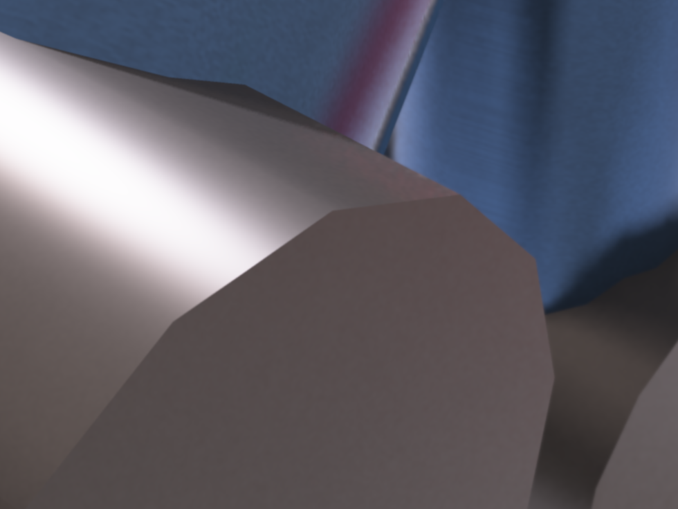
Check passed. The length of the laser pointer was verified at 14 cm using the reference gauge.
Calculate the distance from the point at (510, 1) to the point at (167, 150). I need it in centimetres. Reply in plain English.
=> Straight-line distance, the point at (510, 1) to the point at (167, 150): 25.5 cm.
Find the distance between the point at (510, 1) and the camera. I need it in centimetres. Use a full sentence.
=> The depth of the point at (510, 1) is 49.6 cm.
